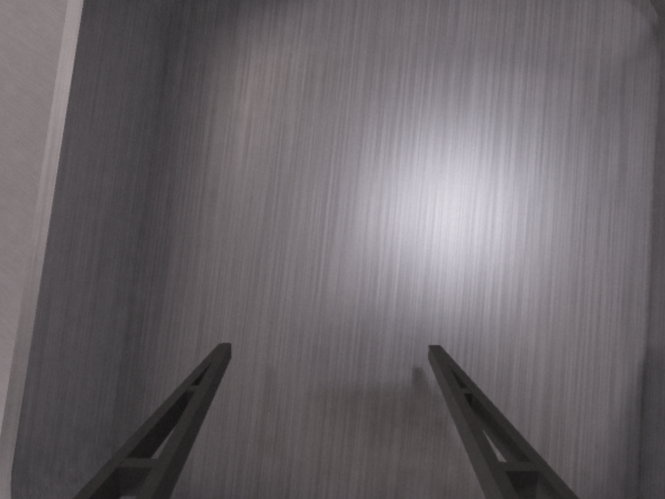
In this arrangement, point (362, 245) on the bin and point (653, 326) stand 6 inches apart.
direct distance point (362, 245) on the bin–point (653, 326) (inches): 6
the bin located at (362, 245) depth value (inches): 11
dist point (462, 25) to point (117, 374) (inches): 11
